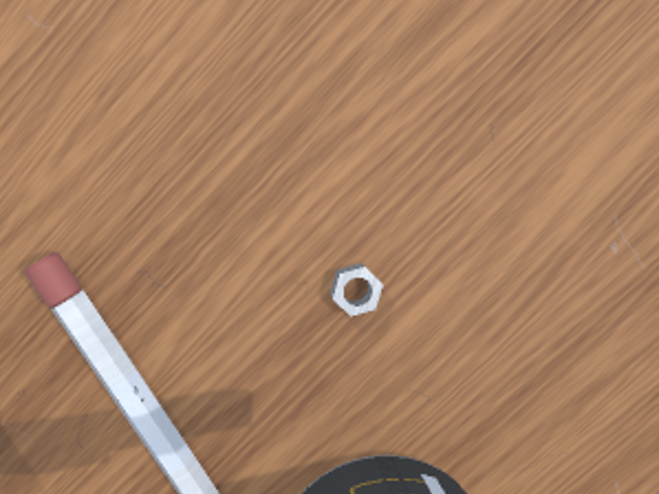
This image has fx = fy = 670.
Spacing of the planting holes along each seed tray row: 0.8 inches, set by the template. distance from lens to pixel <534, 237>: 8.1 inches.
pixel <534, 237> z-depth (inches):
8.1
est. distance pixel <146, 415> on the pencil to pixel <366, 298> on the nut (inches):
2.9
